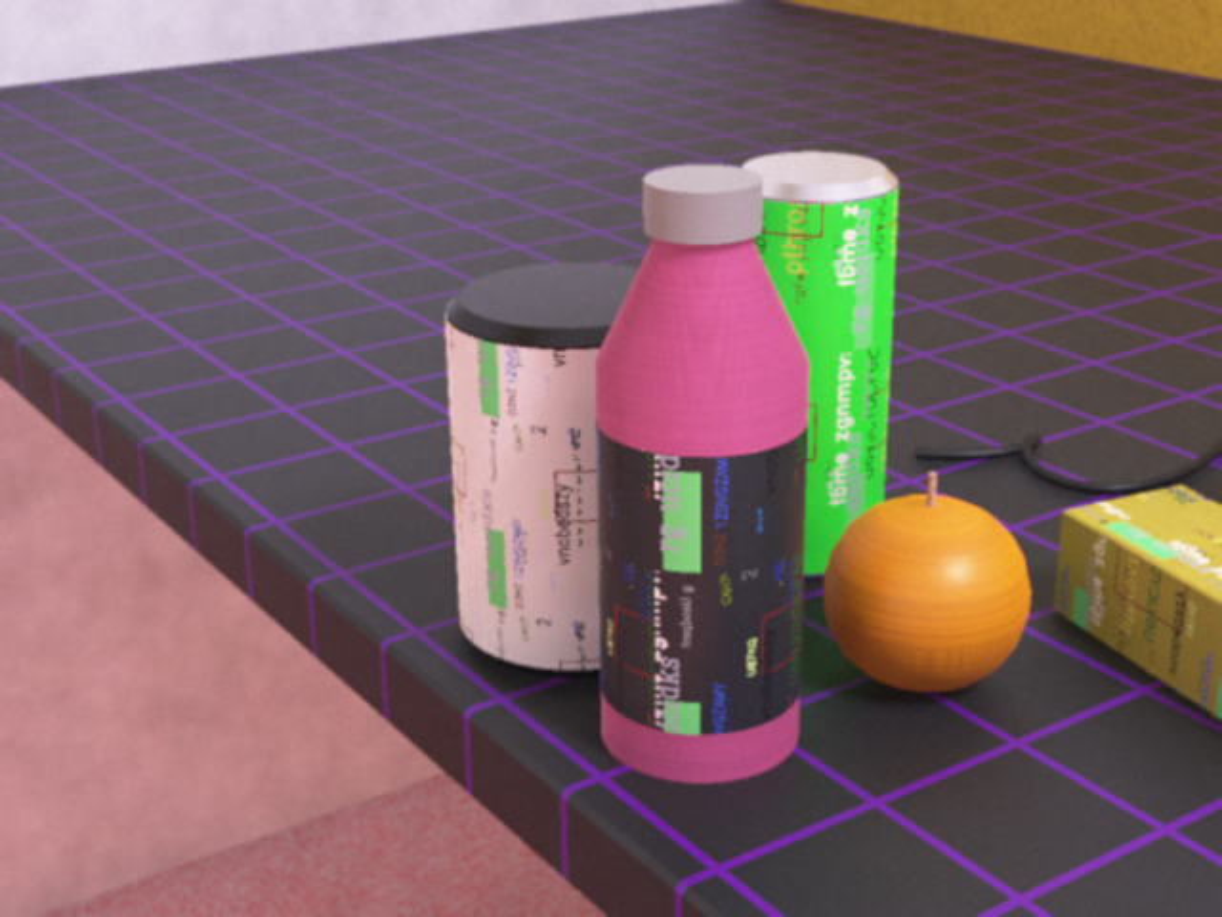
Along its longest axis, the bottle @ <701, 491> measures 16.4 centimetres.
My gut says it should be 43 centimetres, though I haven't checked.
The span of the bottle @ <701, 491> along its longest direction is 16.4 centimetres.
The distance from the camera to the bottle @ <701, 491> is 46.4 centimetres.
